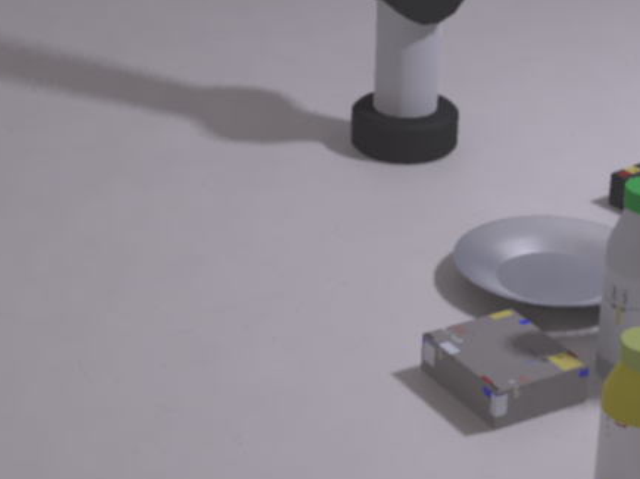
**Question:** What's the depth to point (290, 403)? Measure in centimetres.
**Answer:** 110.7 centimeters

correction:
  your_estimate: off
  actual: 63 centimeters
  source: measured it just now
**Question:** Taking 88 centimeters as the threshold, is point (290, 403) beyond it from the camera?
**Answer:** No

